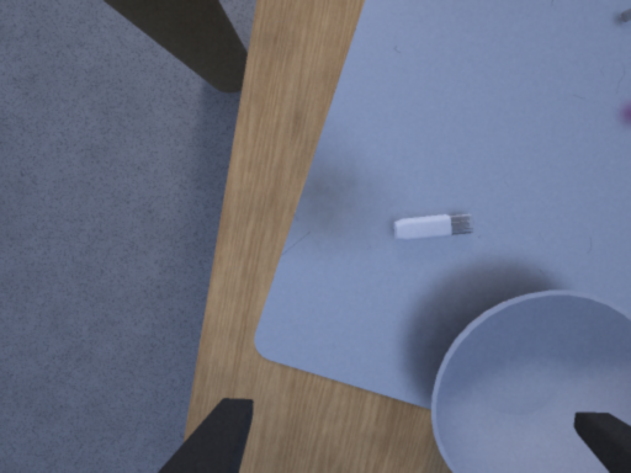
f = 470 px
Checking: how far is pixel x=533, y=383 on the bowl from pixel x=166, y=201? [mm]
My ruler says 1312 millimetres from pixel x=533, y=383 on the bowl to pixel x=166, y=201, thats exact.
1312 millimetres
